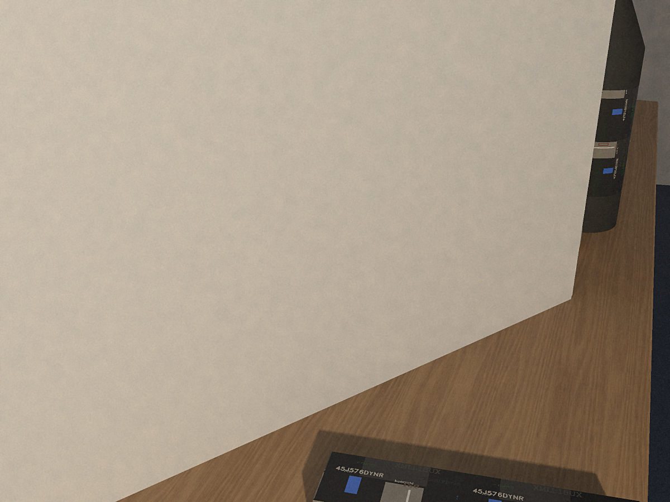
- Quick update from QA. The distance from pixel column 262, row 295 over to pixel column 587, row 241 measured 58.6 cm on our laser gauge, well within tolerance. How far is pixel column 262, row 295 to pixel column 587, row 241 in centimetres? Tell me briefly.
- 58.6 cm
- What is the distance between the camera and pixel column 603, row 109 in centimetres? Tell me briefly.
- Depth: 105.6 cm.
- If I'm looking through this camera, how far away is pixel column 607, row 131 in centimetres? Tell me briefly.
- 106.9 cm.
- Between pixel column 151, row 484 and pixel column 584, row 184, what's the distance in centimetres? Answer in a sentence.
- I get 53.7 cm.
